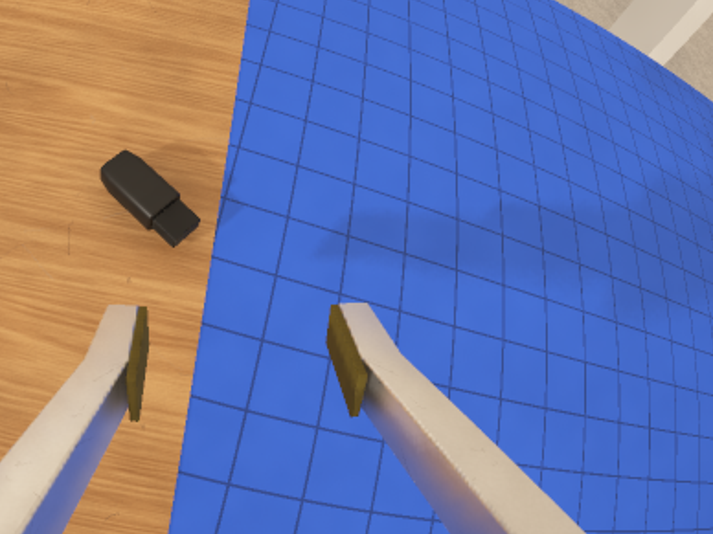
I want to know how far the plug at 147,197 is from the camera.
17.6 cm
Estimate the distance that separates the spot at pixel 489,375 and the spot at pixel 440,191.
8.4 cm
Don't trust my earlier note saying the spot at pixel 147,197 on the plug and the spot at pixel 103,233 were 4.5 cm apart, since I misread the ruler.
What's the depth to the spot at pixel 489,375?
22 cm
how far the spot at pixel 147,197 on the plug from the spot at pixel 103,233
2.1 cm
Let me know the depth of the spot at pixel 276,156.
22 cm
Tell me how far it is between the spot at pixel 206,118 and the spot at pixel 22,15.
10.4 cm
